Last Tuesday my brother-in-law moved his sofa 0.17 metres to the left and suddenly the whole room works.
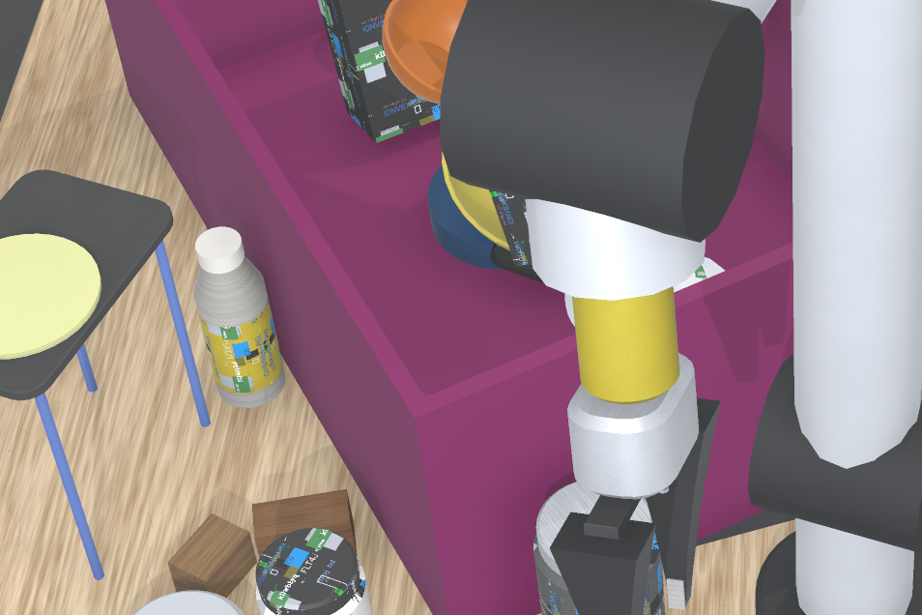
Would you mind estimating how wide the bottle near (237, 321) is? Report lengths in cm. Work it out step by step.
Distance from the camera ≈ 161.6 cm
Edge pixels: (201, 325), (270, 309)
Size in pixels = sqrt((270 - 201)^2 + (325 - 309)^2) = 71 px
Focal length ≈ 2460 px
True size = distance from the camera * size in pixels / focal length = 161.6 * 71 / 2460 = 4.7 cm
